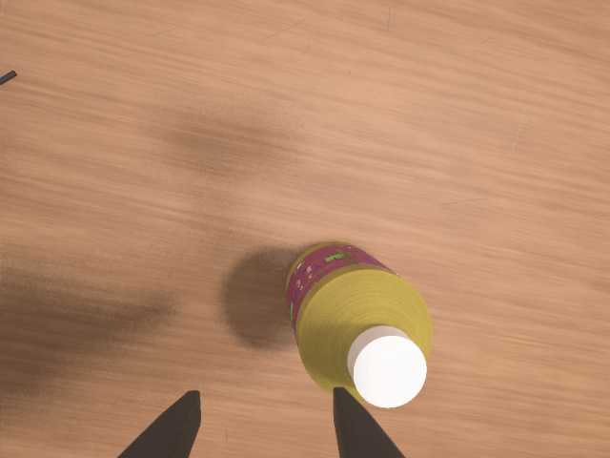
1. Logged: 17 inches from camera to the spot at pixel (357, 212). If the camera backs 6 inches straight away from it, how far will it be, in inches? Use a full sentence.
It works out to 23 inches.
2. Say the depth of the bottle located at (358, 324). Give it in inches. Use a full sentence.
Measured from the camera, the bottle located at (358, 324) is 11 inches away.
